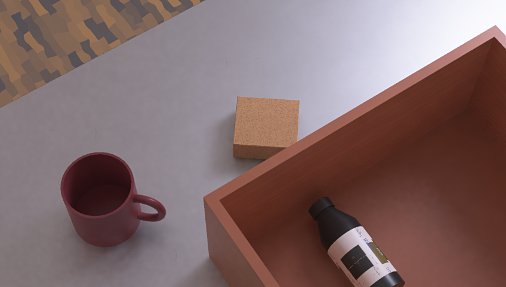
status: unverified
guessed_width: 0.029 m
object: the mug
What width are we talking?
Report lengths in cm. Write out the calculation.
Depth ~ 113.4 cm
Edges: (70, 217), (133, 180)
Size in pixels = sqrt((133 - 70)**2 + (217 - 180)**2) = 73 px
Focal length ~ 970 px
True size = depth * size in pixels / focal length = 113.4 * 73 / 970 = 8.5 cm
